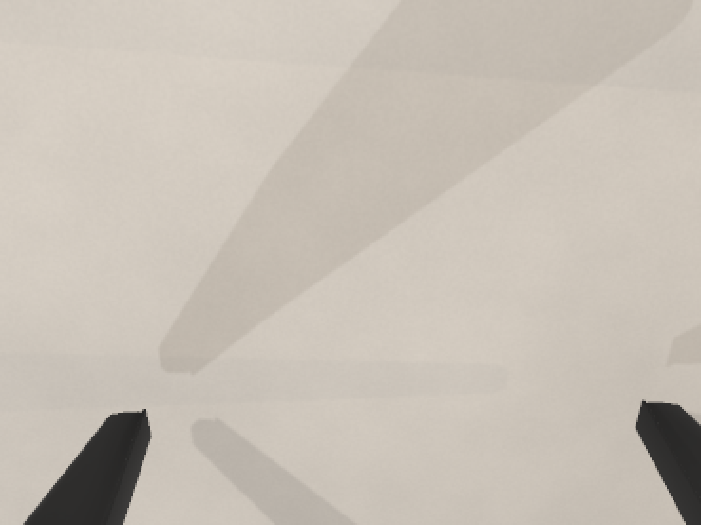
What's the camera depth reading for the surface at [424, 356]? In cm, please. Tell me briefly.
Its depth is about 16.3 cm.
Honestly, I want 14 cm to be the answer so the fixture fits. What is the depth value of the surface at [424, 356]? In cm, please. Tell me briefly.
16.3 cm.
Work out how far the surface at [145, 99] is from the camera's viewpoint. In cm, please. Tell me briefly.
Its depth is about 13.7 cm.
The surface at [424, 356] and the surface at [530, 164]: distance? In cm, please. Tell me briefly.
Roughly 4.7 cm in a straight line.
